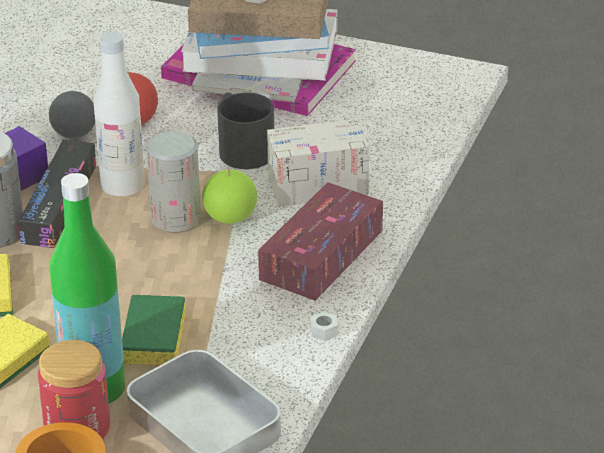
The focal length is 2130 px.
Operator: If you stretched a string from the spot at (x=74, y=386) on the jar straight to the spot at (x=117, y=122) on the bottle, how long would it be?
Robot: About 0.5 m
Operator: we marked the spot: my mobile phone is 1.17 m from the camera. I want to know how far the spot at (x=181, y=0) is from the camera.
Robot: About 4.79 m
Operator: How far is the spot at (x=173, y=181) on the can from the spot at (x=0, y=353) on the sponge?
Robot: About 0.34 m
